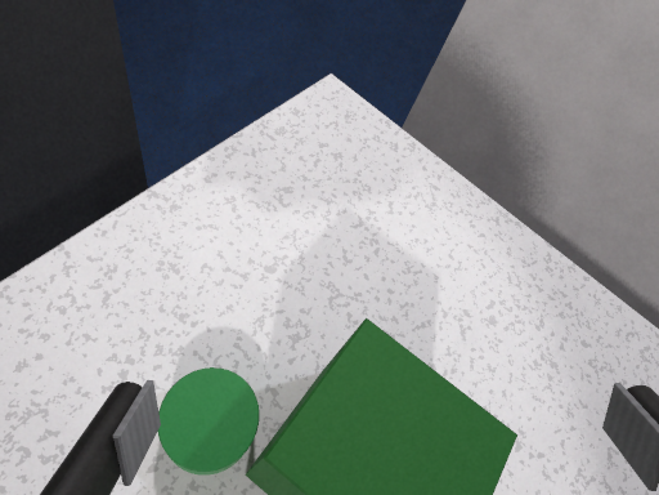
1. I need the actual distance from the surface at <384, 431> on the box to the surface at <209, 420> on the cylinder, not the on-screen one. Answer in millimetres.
87
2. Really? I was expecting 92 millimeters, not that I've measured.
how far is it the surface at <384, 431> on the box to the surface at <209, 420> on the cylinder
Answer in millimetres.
87
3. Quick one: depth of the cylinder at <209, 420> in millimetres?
204
